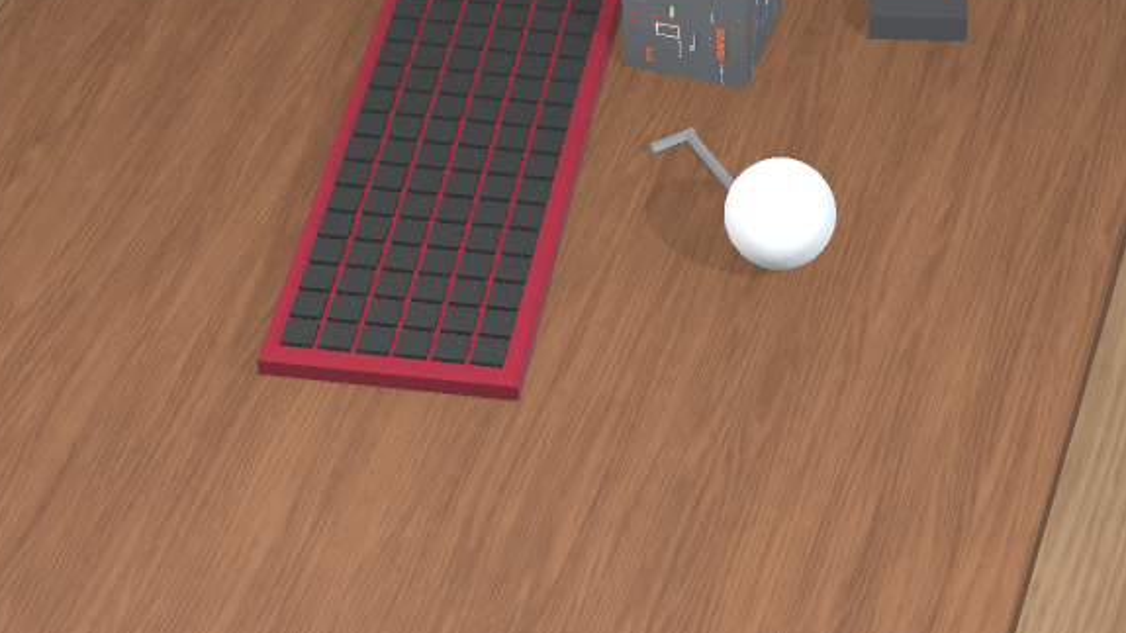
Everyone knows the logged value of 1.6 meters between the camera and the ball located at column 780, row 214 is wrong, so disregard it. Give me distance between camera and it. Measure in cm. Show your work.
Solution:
Physical size ≈ 5.5 cm
Edges: (740, 253), (818, 175)
Size in the image = √((818 − 740)² + (253 − 175)²) = 110 px
Focal length ≈ 3210 px
Depth = focal length × physical size / size in the image = 3210 × 5.5 / 110 = 160.5 cm
